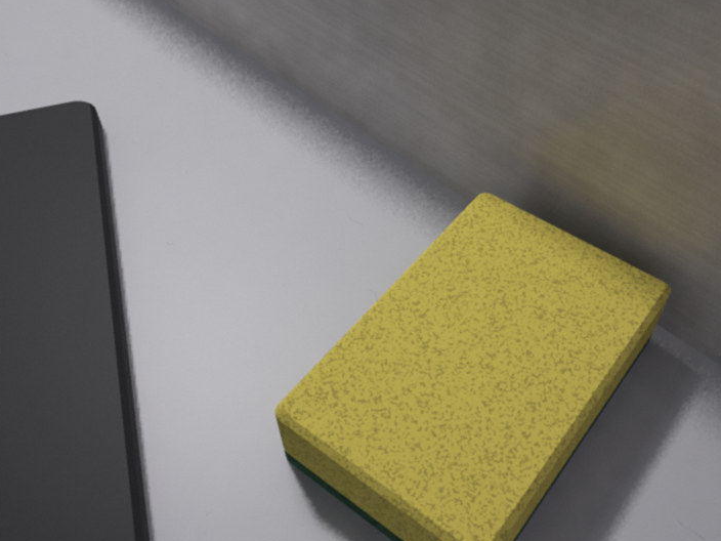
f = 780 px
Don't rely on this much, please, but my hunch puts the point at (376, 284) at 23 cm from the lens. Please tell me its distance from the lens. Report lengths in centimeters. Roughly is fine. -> 29 cm
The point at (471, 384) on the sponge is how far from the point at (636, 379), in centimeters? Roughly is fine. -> 7 cm
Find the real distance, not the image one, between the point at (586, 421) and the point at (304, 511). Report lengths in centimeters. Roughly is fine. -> 9 cm
